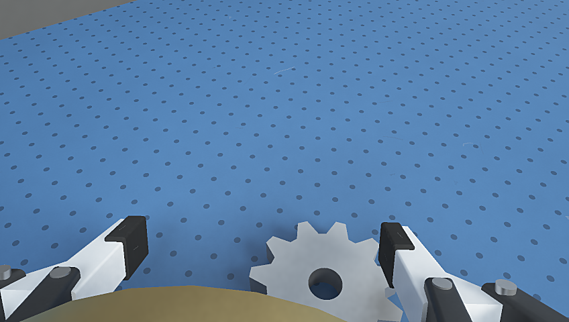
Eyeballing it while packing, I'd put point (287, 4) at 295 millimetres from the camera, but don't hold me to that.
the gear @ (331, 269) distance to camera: 143 millimetres
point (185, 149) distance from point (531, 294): 167 millimetres
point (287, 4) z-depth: 329 millimetres
